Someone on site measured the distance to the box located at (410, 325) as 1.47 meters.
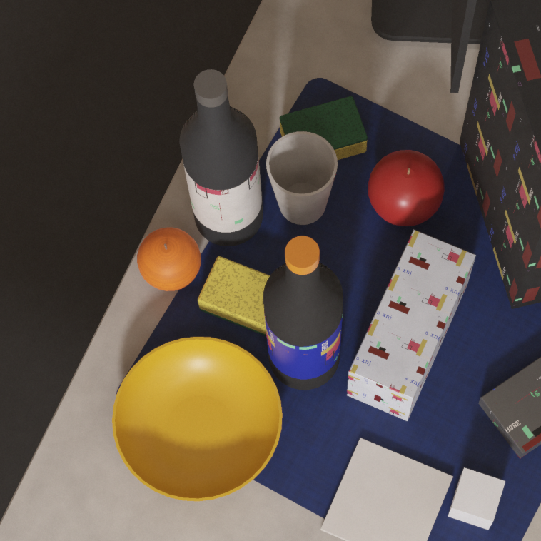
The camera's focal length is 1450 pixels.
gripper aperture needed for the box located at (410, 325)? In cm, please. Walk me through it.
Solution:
Depth ≈ 147.0 cm (given)
Opposite edges: (377, 310), (442, 338)
Apparent size = √((442 − 377)² + (338 − 310)²) = 71 px
True size = depth × apparent size ÷ focal length = 147.0 × 71 ÷ 1450 = 7.2 cm
